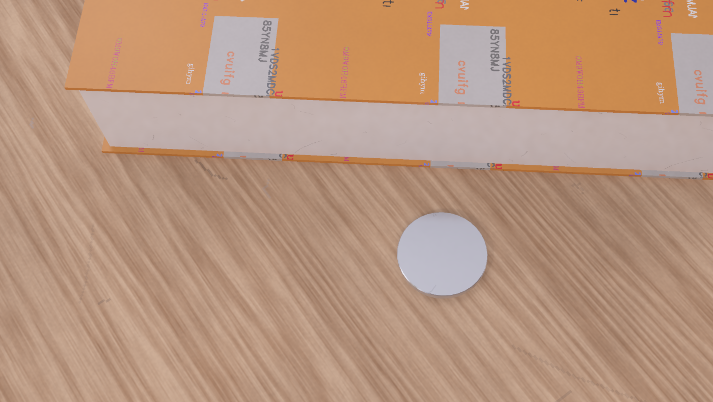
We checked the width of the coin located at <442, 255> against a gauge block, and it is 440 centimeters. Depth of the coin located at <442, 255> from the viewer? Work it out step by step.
440 centimeters can't be right, so I'll go by the picture.
True size ≈ 2.2 cm
Opposite edges: (396, 255), (487, 255)
Apparent size = 487 − 396 = 91 px
Focal length ≈ 880 px
Depth = focal length × true size ÷ apparent size = 880 × 2.2 ÷ 91 = 21.3 cm
